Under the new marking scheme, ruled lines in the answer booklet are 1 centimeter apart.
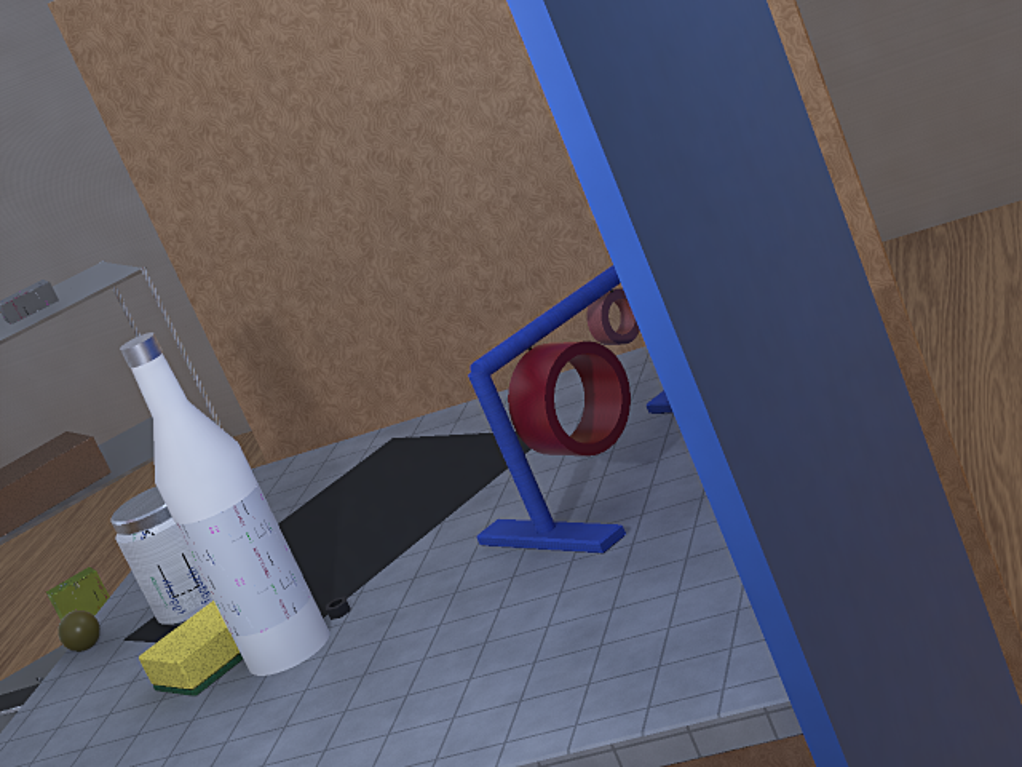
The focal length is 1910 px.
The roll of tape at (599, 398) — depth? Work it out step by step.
Physical span ≈ 10.7 cm
Edges: (508, 397), (629, 397)
Span in pixels = 629 − 508 = 121 px
Distance from the camera = focal length × physical span ÷ span in pixels = 1910 × 10.7 ÷ 121 = 168.9 cm
